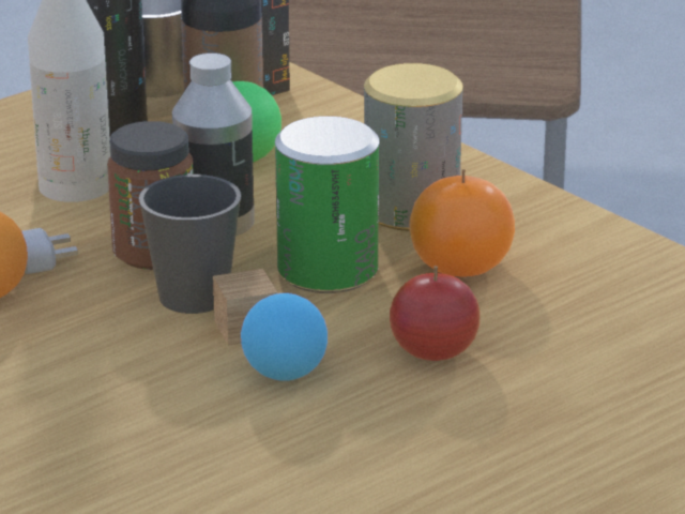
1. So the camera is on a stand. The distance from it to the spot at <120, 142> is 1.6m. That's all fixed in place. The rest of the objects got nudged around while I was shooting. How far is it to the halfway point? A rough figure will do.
That would be 0.8m.
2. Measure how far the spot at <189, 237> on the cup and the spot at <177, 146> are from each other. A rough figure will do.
Straight-line distance, the spot at <189, 237> on the cup to the spot at <177, 146>: 0.1m.
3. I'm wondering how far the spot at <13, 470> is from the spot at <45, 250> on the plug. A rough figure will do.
The 3D distance between the spot at <45, 250> on the plug and the spot at <13, 470> comes to 0.3m.
